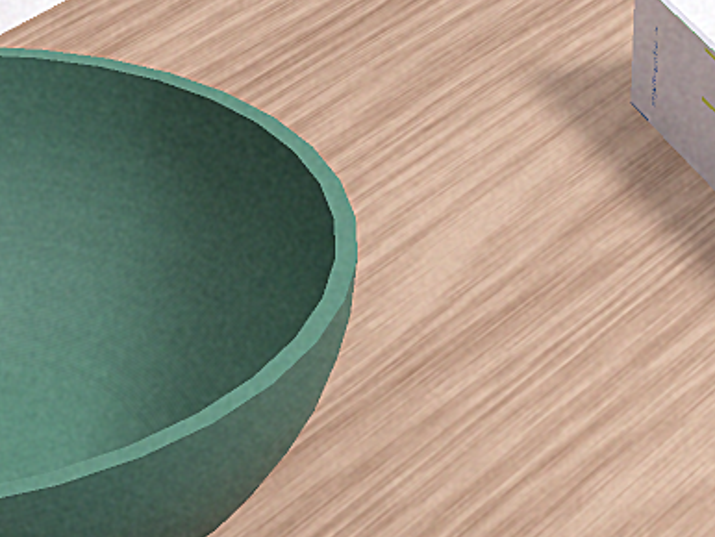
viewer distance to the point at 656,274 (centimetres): 47
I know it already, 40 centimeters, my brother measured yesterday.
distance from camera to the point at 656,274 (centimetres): 40
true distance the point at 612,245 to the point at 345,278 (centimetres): 9
